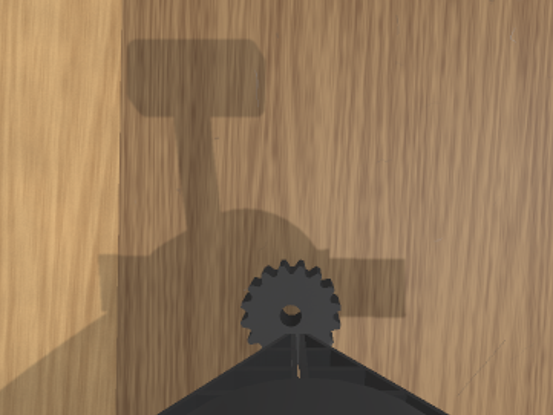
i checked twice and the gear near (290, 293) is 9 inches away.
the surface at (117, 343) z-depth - 10.1 inches.
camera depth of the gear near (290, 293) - 9 inches.
